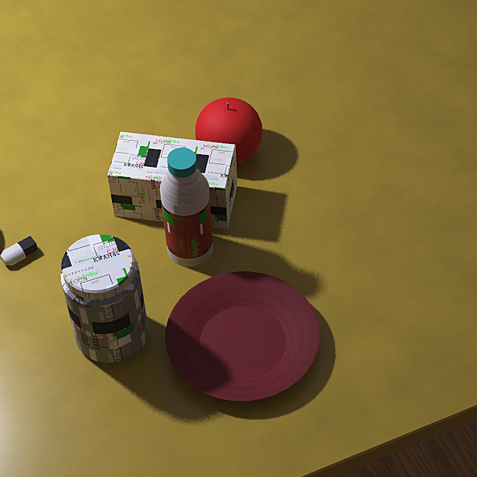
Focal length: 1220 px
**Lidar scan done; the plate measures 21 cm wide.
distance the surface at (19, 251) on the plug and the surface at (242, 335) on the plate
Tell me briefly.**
Straight line: 35.1 cm.

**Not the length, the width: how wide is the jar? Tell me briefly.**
9.8 cm wide.

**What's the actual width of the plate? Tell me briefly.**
21 cm

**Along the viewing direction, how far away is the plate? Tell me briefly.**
That's 169 cm.

